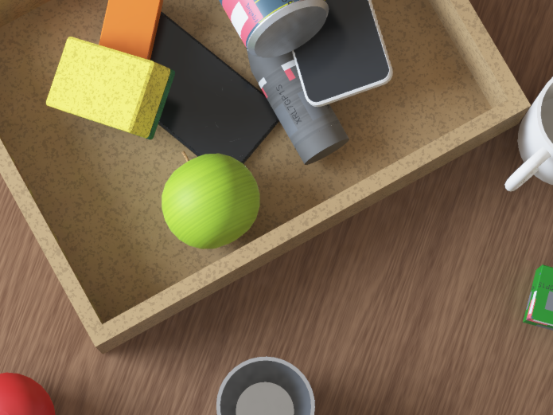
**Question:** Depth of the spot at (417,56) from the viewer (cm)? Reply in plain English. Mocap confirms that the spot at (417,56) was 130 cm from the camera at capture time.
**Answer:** The camera sees the spot at (417,56) at a depth of 130 cm.

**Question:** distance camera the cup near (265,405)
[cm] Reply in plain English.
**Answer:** The distance from the camera to the cup near (265,405) is 126 cm.

